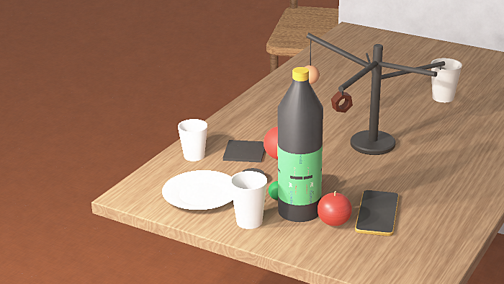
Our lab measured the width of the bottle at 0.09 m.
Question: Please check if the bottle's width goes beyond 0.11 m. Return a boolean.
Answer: False

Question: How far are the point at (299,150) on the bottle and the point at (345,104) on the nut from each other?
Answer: I get 0.24 m.

